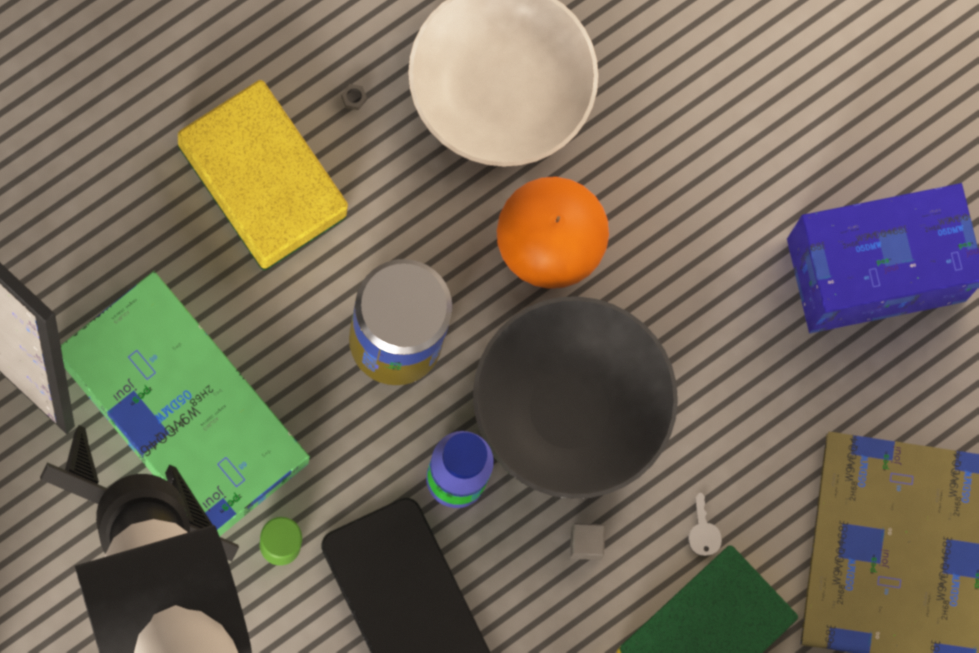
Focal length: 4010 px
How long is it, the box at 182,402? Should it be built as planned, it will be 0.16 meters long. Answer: Around 0.17 meters long.
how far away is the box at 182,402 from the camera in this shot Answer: It's about 2.79 meters away.
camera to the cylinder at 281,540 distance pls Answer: It's 2.77 meters away.
